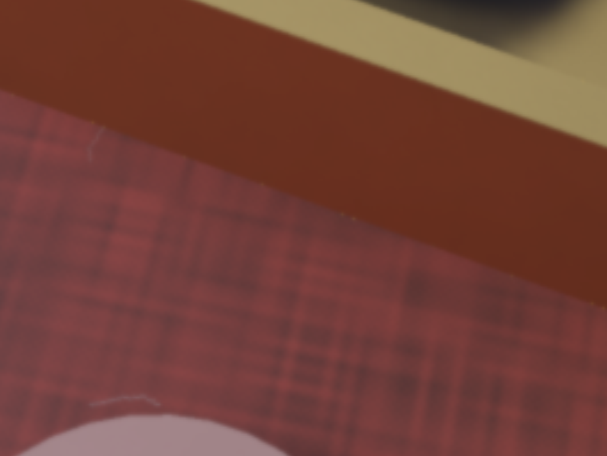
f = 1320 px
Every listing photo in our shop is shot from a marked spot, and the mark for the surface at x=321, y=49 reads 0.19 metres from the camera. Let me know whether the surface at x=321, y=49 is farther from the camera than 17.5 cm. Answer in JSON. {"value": true}
